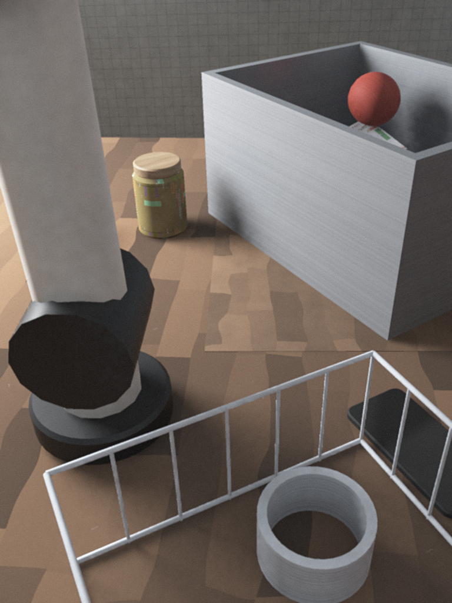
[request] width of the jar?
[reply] 7.2 centimeters.
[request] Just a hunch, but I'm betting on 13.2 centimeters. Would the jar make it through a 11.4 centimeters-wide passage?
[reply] Yes.
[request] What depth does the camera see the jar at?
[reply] 87.8 centimeters.
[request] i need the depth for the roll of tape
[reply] 51.4 centimeters.
